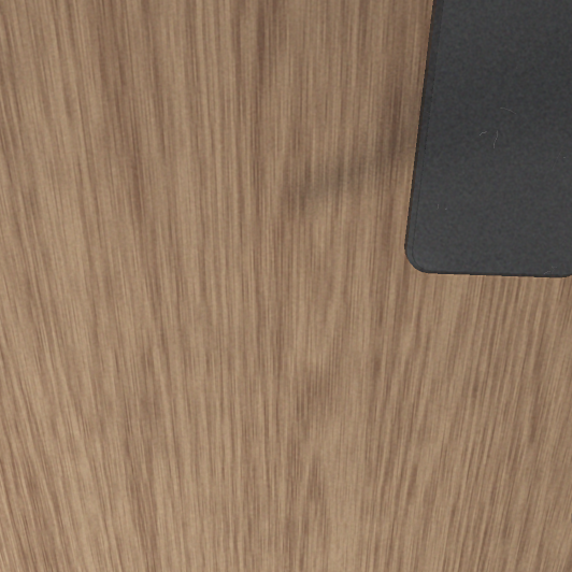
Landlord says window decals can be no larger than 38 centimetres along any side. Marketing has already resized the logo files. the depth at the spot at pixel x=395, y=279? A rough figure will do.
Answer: 20 centimetres
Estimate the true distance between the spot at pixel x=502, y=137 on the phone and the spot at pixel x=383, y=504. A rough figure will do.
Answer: 18 centimetres
